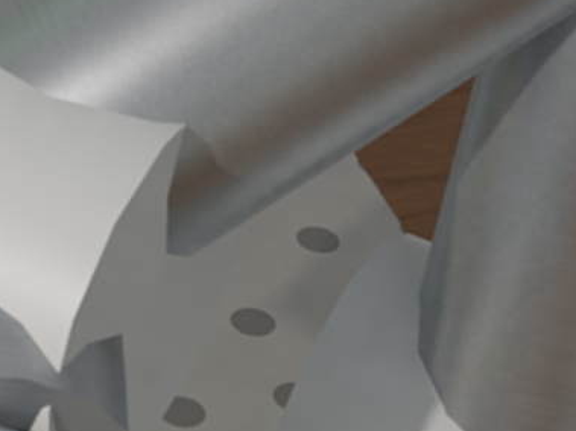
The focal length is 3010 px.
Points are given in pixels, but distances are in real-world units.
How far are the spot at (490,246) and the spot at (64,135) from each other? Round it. 13 cm
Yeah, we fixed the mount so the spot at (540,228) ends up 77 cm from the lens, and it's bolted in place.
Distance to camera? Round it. 77 cm
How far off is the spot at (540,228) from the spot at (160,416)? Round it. 11 cm
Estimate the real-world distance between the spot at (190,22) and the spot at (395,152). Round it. 201 cm
